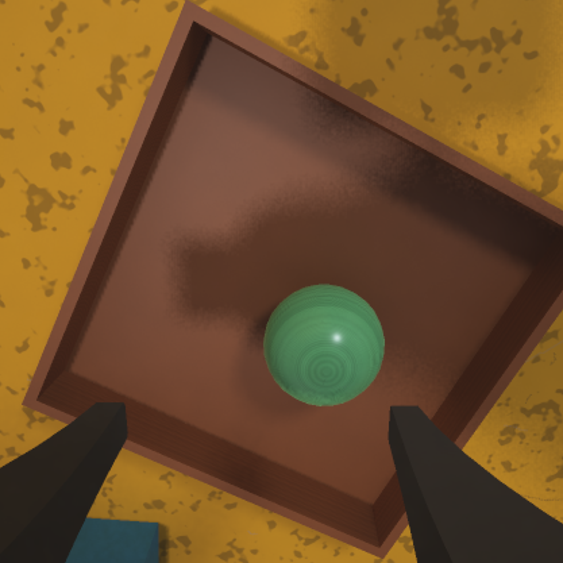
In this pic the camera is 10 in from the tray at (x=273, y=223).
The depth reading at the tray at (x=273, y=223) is 10 in.
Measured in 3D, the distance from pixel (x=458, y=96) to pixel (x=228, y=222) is 5 in.
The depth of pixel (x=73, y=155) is 10 in.
